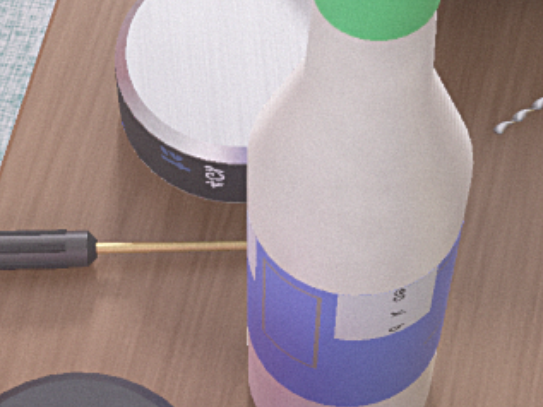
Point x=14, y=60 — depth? Approximately 182 cm.
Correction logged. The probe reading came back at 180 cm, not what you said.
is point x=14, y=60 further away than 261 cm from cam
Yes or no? No.
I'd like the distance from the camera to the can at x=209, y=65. Approximately 64.2 cm.
